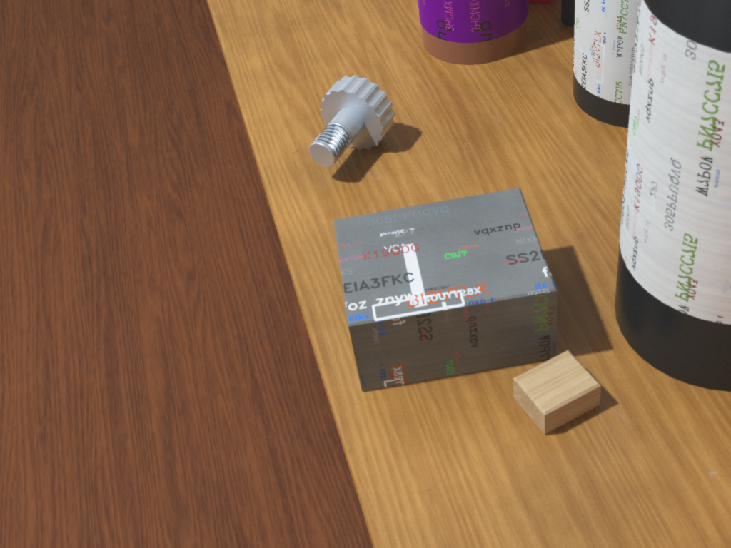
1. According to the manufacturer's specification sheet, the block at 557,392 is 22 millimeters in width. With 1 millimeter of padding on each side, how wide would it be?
24 millimeters
